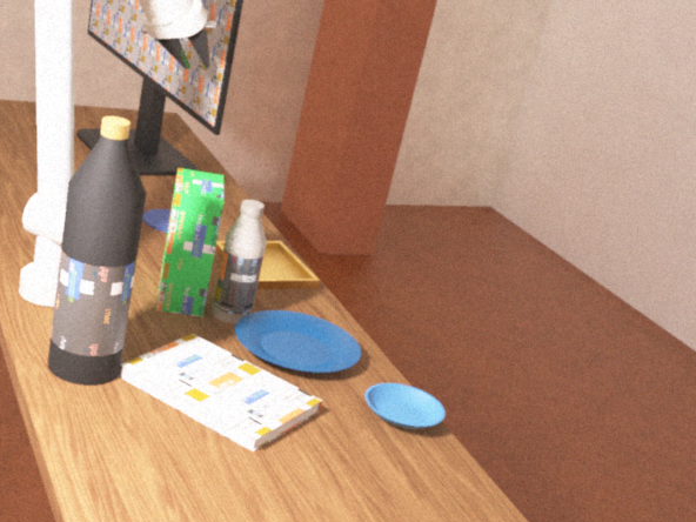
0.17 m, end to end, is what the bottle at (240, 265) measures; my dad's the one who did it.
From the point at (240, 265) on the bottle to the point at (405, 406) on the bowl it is 0.29 m.
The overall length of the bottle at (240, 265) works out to 0.17 m.
